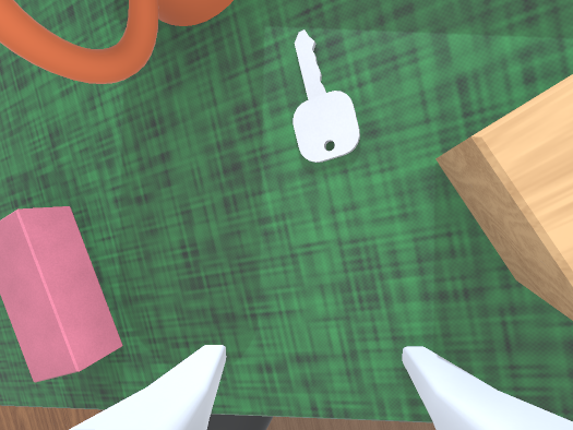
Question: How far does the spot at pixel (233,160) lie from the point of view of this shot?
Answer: 0.127 m

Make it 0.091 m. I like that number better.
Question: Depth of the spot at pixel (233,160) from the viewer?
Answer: 0.127 m

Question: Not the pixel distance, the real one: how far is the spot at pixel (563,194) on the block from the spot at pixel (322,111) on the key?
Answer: 0.076 m

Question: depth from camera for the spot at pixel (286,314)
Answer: 0.125 m

